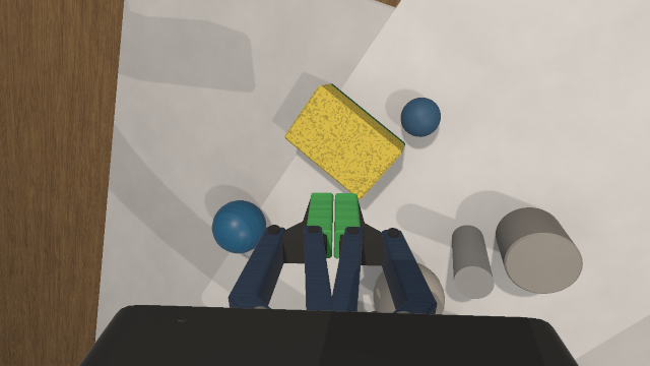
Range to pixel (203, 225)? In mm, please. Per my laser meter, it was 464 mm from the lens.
464 mm
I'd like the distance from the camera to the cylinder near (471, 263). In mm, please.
Approx. 291 mm
